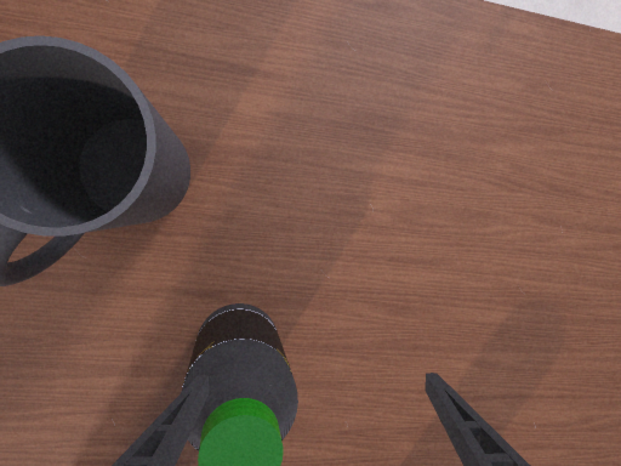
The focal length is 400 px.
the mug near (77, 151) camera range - 225 millimetres
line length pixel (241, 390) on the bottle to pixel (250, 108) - 171 millimetres
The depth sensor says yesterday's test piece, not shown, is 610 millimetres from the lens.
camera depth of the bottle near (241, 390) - 158 millimetres
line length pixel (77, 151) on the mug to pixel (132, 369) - 136 millimetres
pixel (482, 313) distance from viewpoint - 293 millimetres
